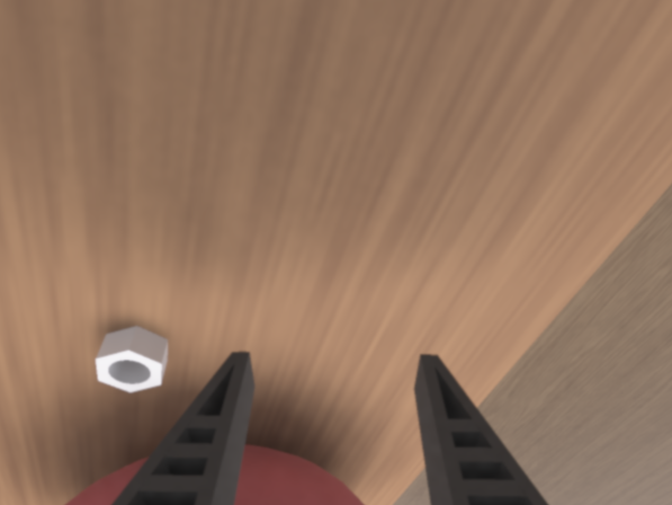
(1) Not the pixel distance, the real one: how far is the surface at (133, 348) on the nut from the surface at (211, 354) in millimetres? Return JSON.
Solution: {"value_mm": 27}
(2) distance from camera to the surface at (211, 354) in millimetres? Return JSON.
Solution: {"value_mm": 154}
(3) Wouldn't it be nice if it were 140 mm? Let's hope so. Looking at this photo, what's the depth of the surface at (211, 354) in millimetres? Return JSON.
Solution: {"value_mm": 154}
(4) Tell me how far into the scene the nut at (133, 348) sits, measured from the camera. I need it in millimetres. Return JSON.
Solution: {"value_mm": 134}
